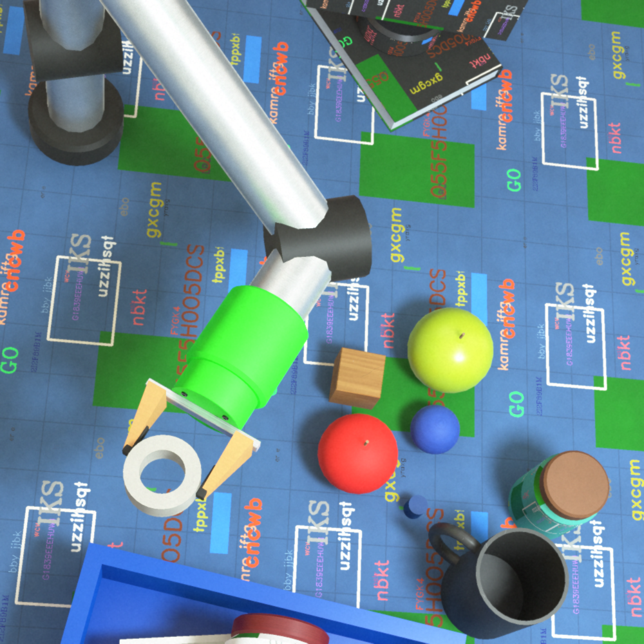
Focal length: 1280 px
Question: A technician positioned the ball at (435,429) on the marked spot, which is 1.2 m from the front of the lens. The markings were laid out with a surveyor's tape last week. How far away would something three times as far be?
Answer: 3.6 m

